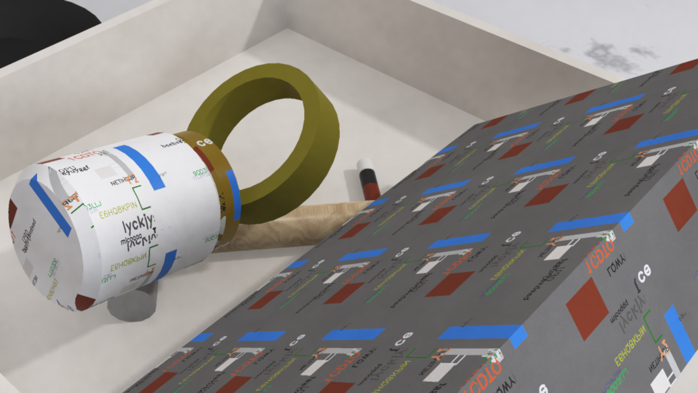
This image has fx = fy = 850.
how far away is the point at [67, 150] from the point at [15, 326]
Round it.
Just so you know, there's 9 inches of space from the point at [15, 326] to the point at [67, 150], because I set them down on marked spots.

Measured point to point, the point at [15, 326] and the point at [67, 150] are 9 inches apart.

